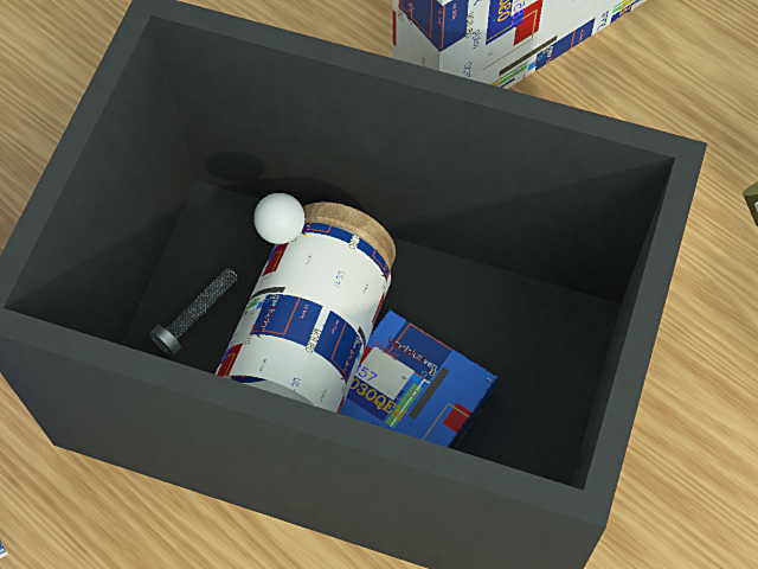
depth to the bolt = 76.2 centimetres
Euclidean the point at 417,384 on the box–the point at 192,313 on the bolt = 14.1 centimetres
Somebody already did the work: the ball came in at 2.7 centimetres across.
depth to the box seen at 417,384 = 73.2 centimetres
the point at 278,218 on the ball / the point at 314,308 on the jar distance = 5.4 centimetres
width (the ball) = 2.7 centimetres
